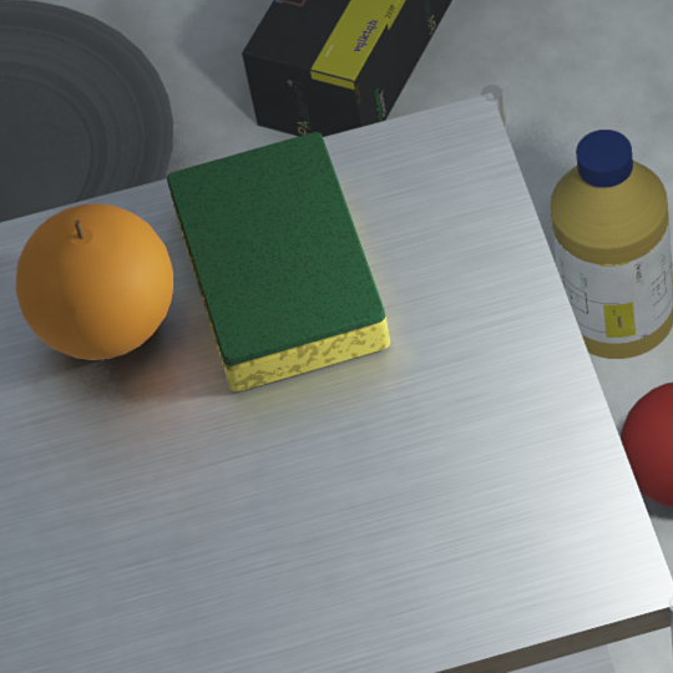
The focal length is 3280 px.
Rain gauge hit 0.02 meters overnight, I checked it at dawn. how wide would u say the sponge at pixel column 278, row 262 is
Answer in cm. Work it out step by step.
Depth ≈ 147.3 cm
Opposite edges: (199, 285), (357, 235)
Size in pixels = sqrt((357 - 199)^2 + (285 - 235)^2) = 166 px
Actual size = depth * size in pixels / focal length = 147.3 * 166 / 3280 = 7.5 cm
